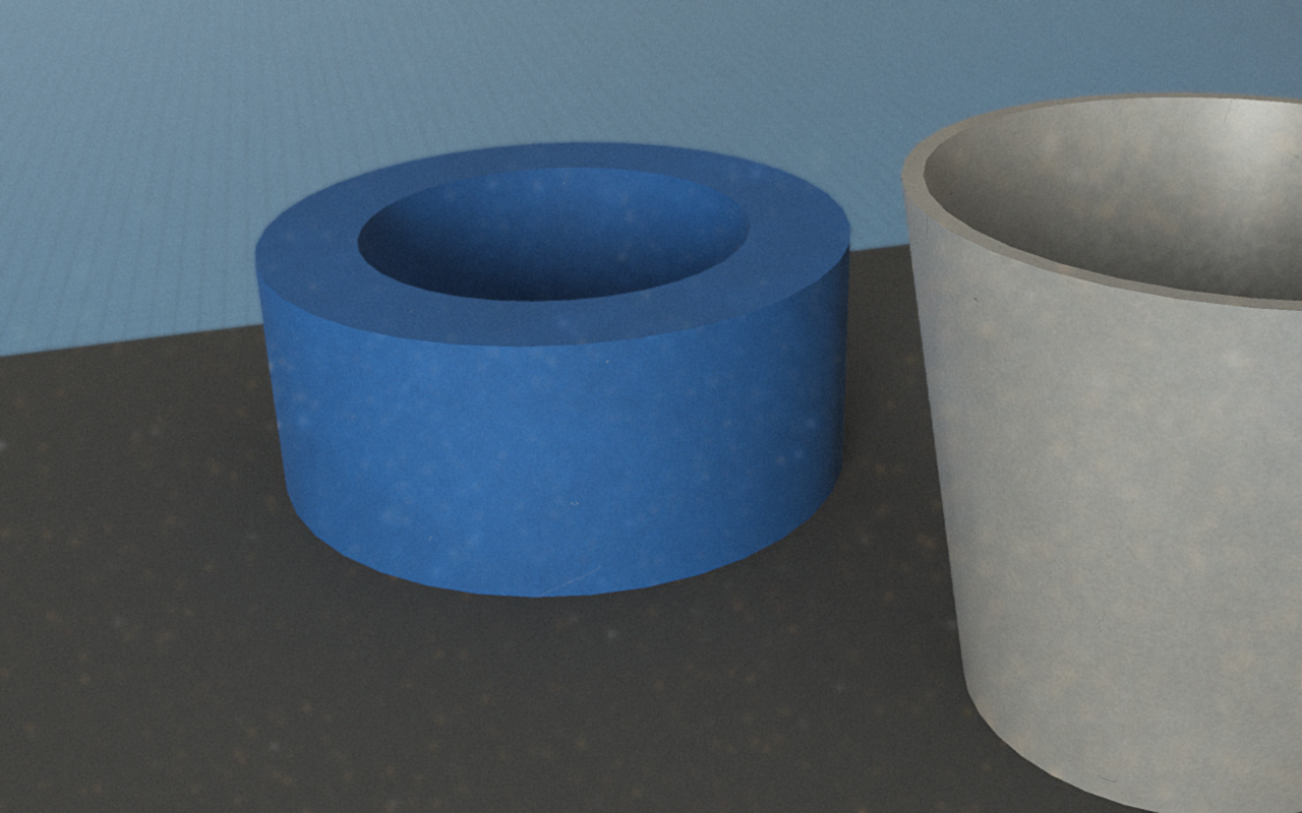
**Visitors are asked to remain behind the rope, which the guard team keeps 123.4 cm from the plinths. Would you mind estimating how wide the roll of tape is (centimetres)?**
10.7 cm

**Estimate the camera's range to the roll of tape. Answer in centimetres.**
25.9 cm

